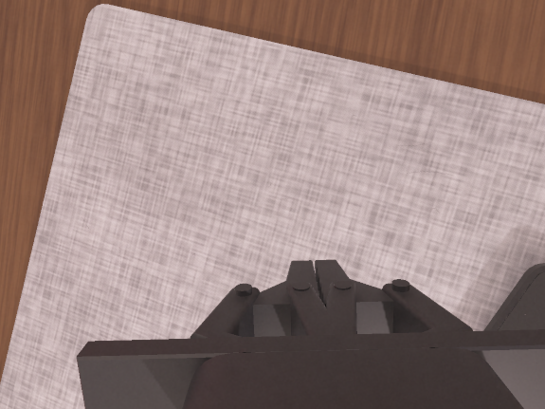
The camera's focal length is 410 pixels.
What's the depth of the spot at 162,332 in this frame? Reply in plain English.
Close to 22 centimeters.
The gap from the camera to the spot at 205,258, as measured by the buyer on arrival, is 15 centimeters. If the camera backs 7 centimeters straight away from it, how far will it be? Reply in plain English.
That would be 22 centimeters.
